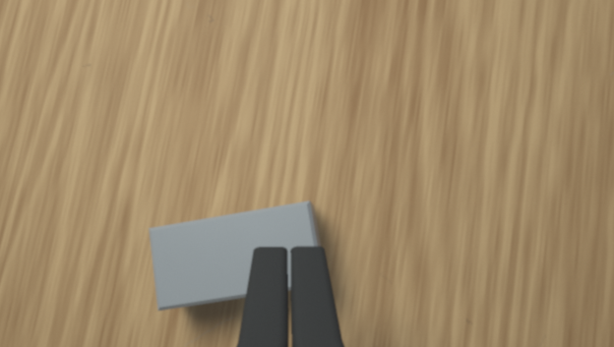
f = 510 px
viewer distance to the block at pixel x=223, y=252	0.16 meters.
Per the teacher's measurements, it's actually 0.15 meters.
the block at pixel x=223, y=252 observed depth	0.15 meters.
